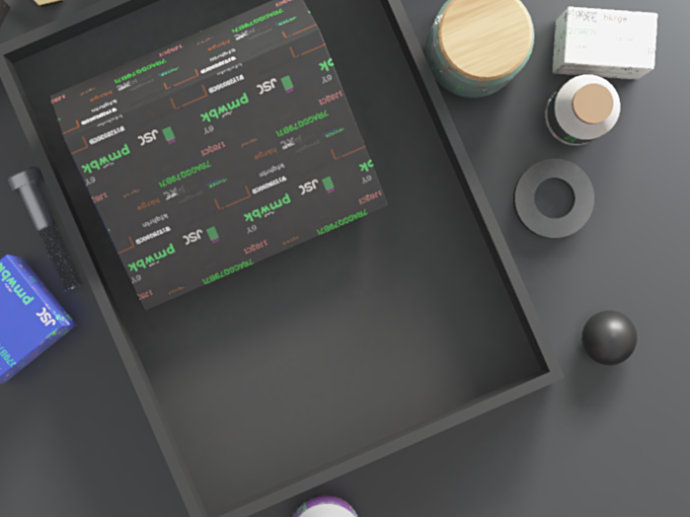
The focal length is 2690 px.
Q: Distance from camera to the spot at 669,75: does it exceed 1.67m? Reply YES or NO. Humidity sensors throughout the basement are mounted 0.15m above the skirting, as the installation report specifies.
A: YES
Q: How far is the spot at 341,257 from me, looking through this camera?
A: 2.1m
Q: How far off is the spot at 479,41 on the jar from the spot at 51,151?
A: 0.36m
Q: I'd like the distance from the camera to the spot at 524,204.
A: 2.09m
